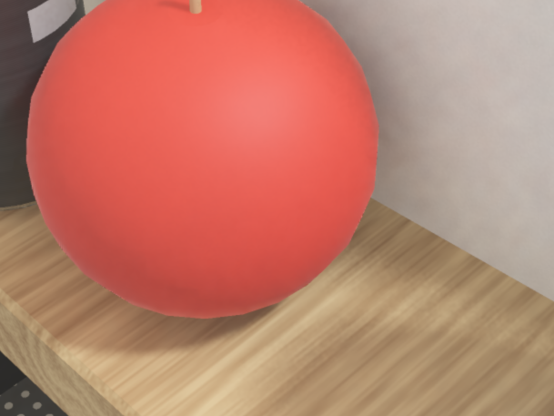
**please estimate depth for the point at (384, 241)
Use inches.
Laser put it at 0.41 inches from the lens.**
I think there's been a mix-up: it looks like 11.6 inches, not 0.41 inches.

